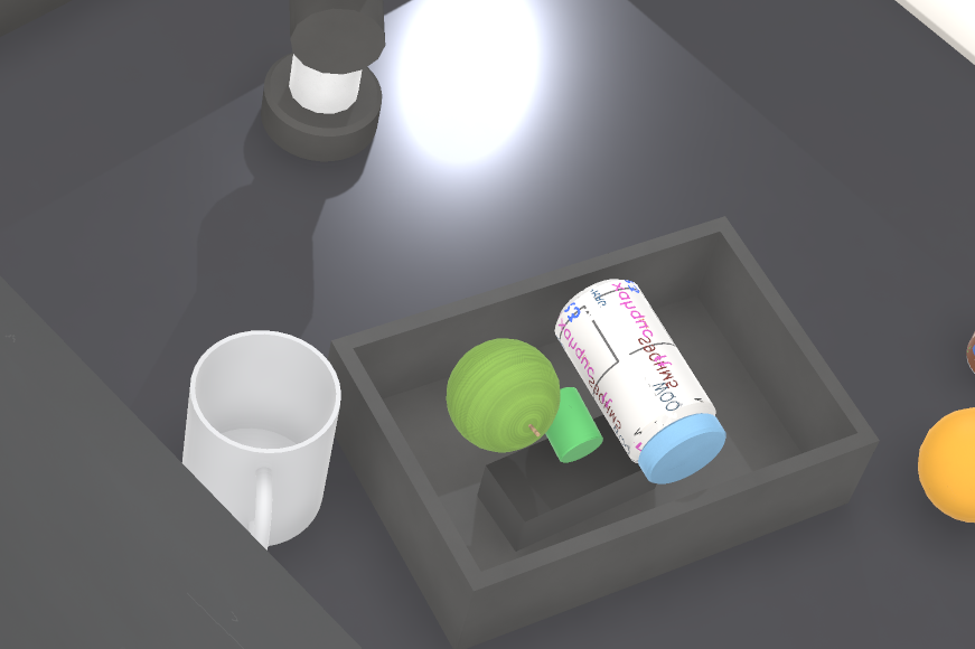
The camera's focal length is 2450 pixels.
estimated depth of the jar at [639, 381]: 156 centimeters
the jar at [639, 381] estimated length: 14 centimeters
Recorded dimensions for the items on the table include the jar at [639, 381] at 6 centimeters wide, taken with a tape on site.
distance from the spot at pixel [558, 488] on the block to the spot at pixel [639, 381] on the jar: 8 centimeters
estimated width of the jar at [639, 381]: 6 centimeters
